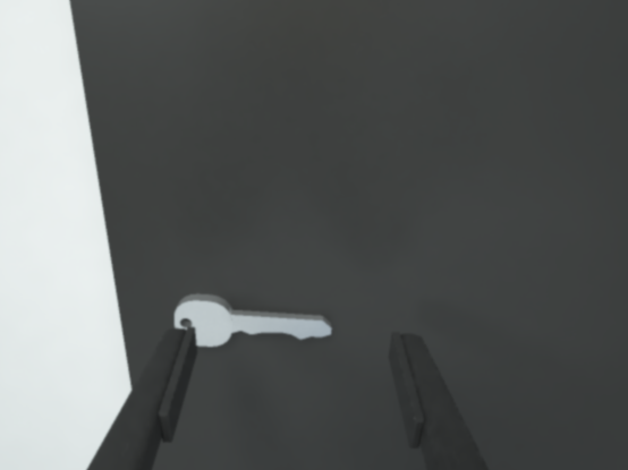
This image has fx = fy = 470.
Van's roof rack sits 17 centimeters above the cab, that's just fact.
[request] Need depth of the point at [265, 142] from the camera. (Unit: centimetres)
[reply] 12.7 centimetres
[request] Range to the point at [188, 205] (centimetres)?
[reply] 13.5 centimetres
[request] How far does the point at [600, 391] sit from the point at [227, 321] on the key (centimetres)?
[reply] 13.3 centimetres
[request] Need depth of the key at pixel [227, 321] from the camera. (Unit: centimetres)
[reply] 15.1 centimetres
